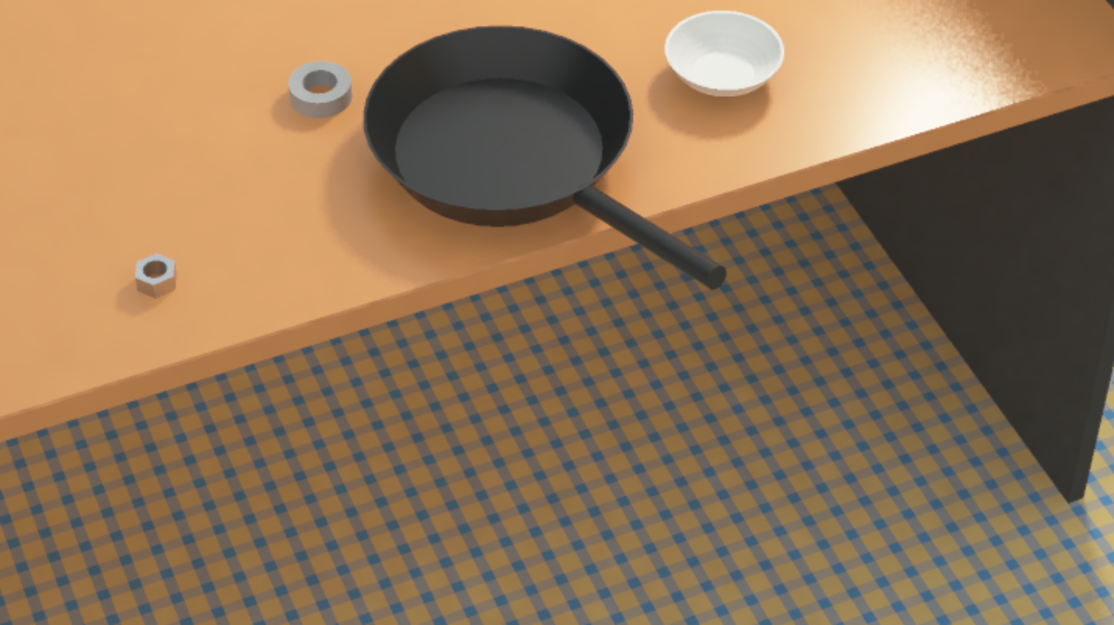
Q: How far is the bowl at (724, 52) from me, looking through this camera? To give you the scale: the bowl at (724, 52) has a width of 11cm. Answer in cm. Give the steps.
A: Real span ≈ 11.0 cm (your figure)
Opposite edges: (666, 53), (783, 53)
Span in the image = 783 − 666 = 117 px
Focal length ≈ 2590 px
Depth = focal length × real span / span in the image = 2590 × 11.0 / 117 = 243.5 cm
